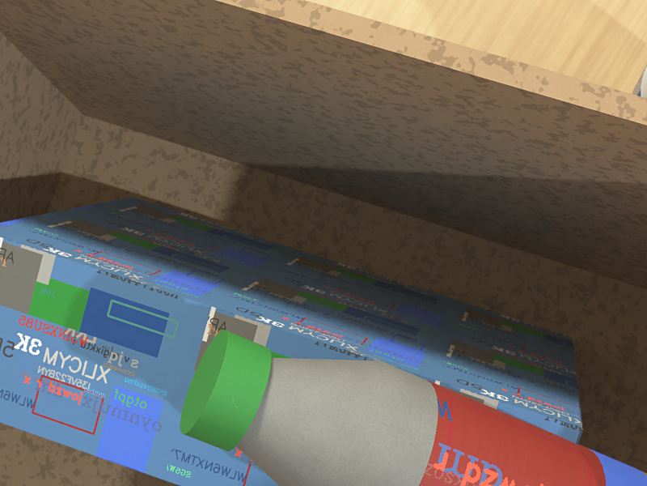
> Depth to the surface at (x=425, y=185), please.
I'd estimate 0.469 m.
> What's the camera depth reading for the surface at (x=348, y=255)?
0.539 m from the camera.
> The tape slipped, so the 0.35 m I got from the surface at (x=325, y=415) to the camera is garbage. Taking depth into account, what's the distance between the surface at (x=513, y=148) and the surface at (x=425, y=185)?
About 0.092 m apart.
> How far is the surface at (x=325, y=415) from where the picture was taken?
Roughly 0.324 m from the viewpoint.
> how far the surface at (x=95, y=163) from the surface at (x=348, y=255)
Roughly 0.122 m in a straight line.
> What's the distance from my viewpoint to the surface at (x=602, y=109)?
Estimated at 0.319 m.
